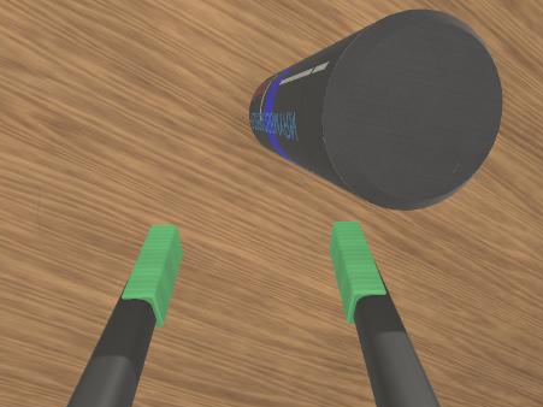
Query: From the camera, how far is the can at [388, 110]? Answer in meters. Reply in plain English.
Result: Maybe 0.079m.
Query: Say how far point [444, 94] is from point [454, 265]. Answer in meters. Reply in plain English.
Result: It's about 0.228m.
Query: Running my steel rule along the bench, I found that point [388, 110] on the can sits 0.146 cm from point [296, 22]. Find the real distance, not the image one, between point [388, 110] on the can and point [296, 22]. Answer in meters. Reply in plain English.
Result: I think there's been a mix-up: it looks like 0.146m, not 0.146 cm.
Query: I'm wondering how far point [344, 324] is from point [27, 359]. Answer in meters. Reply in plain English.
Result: Approximately 0.221m.
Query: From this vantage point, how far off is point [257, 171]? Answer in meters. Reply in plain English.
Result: That's 0.214m.
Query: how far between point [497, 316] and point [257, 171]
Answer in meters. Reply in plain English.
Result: Close to 0.249m.
